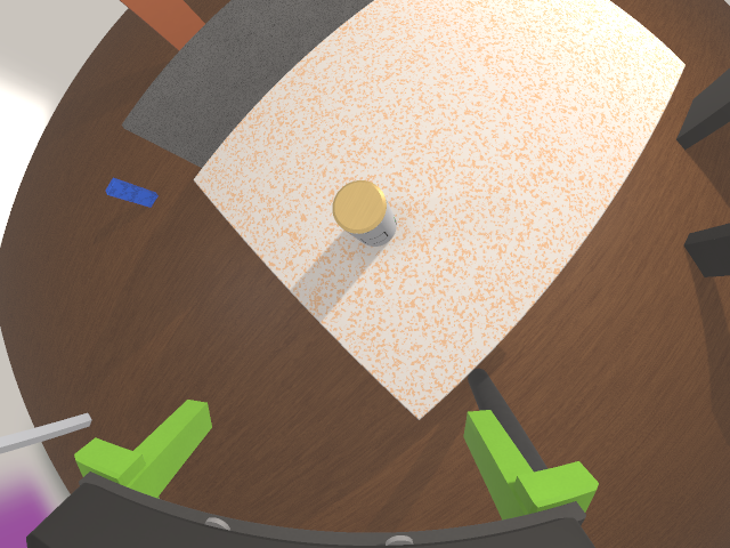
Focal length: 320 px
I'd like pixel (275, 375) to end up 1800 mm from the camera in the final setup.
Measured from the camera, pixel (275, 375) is 1488 mm away.
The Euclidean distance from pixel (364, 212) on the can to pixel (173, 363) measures 1795 mm.
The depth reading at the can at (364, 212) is 370 mm.
